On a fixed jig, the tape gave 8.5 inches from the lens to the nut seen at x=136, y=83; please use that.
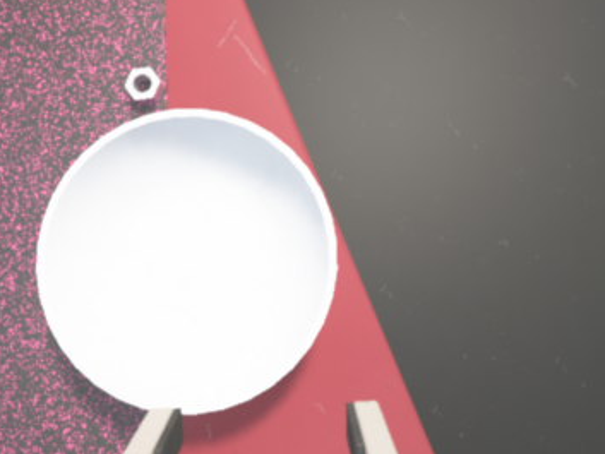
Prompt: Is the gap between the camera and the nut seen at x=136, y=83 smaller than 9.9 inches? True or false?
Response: True

